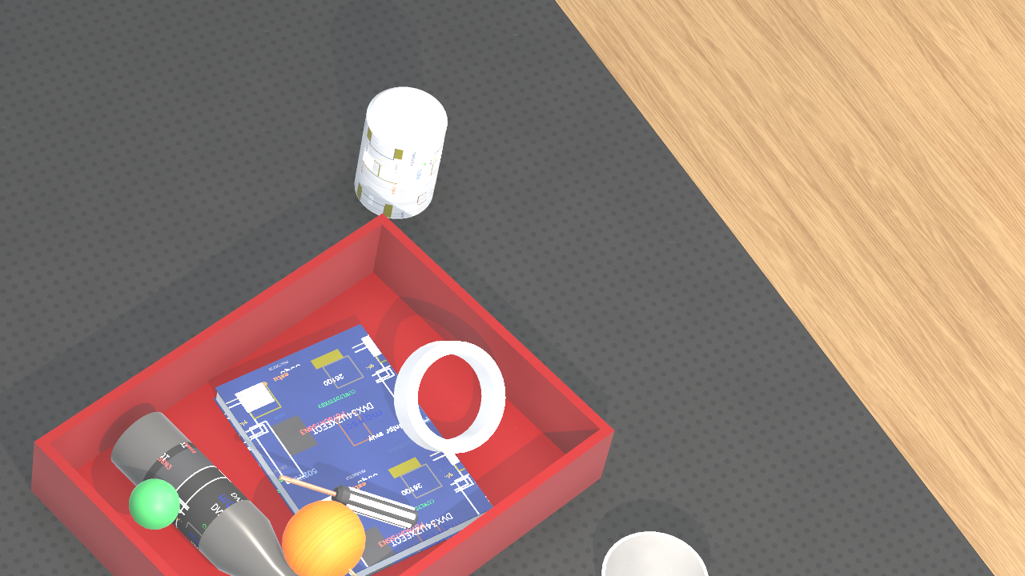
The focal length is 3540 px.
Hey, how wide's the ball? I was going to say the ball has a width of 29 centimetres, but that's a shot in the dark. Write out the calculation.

Distance ≈ 296.0 cm
Endpoints: (136, 522), (172, 486)
Span in pixels = sqrt((172 - 136)^2 + (522 - 486)^2) = 51 px
True span = distance * span in pixels / focal length = 296.0 * 51 / 3540 = 4.3 cm
